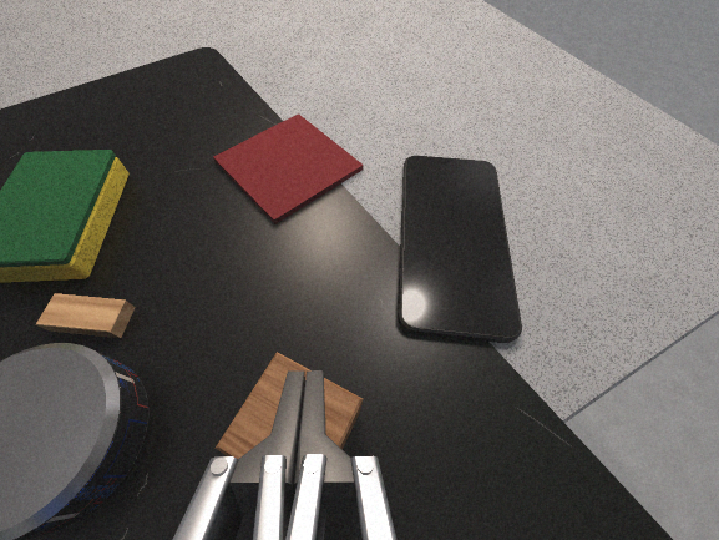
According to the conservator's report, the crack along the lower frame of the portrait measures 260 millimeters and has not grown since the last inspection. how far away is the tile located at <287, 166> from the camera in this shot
277 millimeters.
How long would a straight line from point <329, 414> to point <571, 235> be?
226 millimeters.
